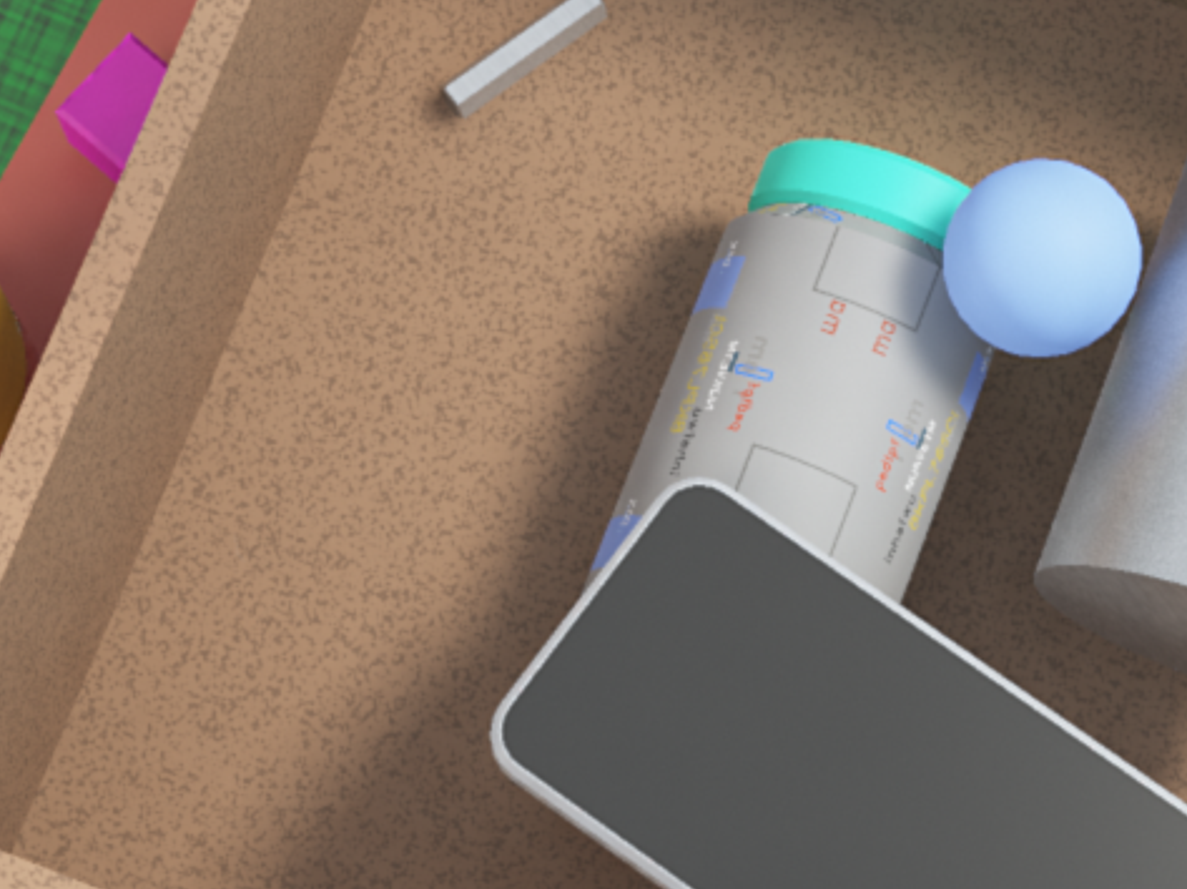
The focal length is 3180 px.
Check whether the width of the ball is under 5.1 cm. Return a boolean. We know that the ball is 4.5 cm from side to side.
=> True
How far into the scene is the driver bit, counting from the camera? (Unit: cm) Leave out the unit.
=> 84
